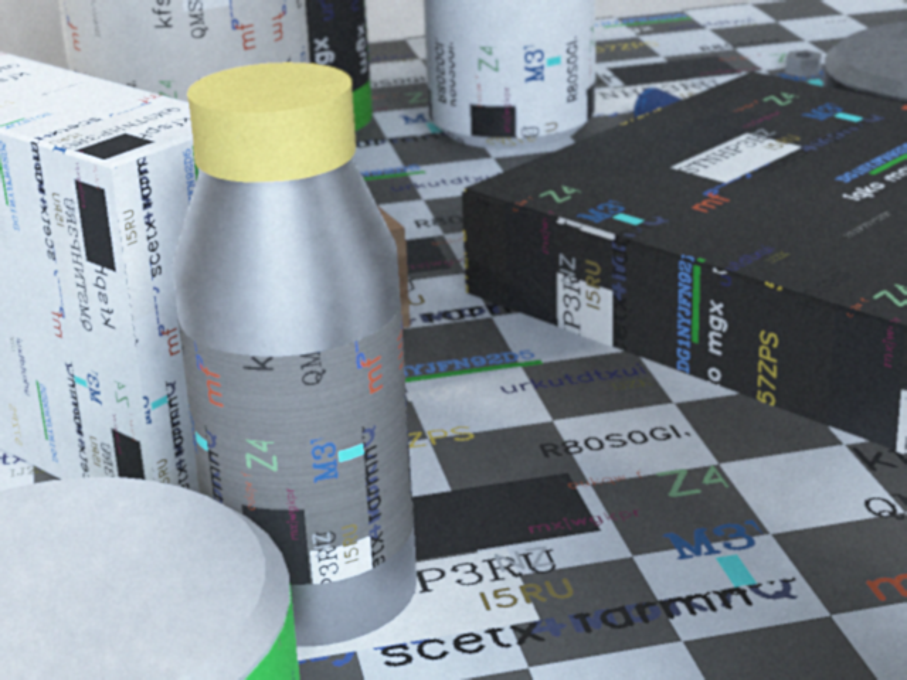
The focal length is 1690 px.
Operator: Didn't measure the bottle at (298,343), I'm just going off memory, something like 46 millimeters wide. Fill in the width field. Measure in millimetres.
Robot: 42
